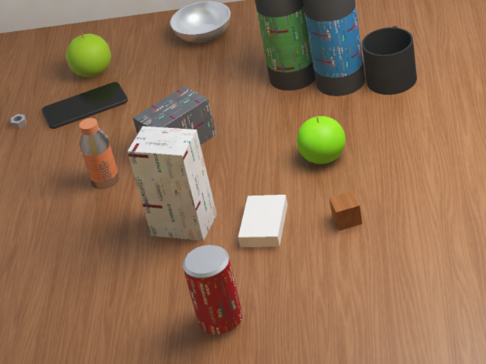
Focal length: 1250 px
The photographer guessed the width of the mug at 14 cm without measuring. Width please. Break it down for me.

Depth ≈ 216.5 cm
Endpoints: (365, 64), (414, 57)
Size in pixels = sqrt((414 - 365)^2 + (64 - 57)^2) = 49 px
Physical size = depth * size in pixels / focal length = 216.5 * 49 / 1250 = 8.5 cm
